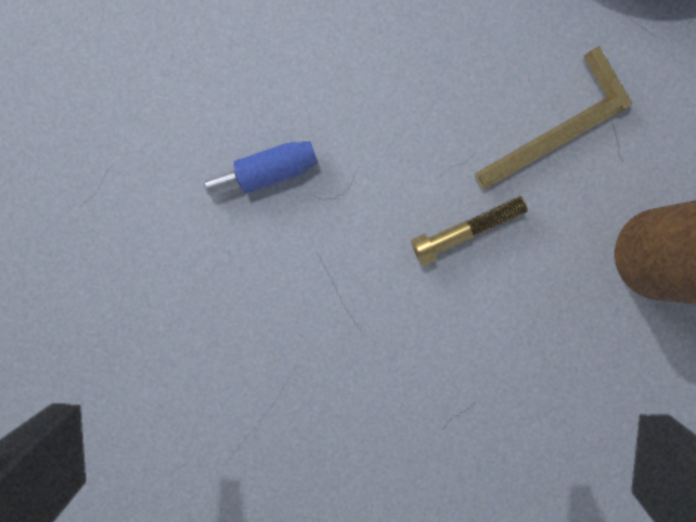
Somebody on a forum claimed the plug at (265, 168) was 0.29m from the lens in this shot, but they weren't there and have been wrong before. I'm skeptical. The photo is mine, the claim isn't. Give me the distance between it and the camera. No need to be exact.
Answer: 0.19m
